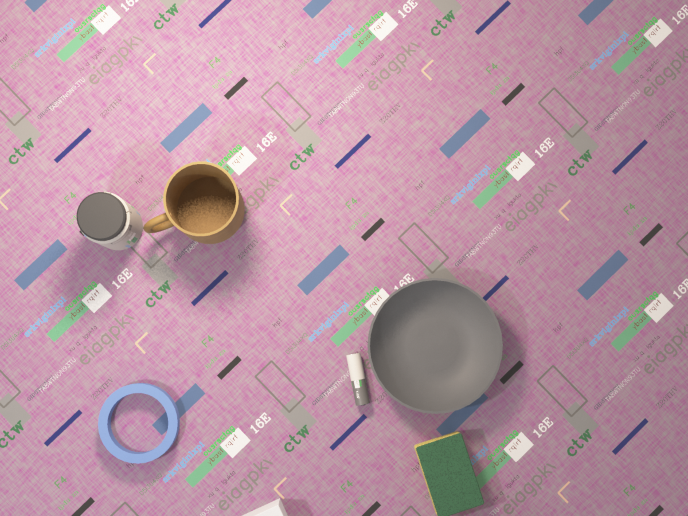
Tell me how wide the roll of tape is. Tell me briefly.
0.1 m, roughly.
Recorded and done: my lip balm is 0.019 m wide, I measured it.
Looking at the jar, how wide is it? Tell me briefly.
Roughly 0.06 m.
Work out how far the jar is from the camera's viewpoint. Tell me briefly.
Close to 1.33 m.
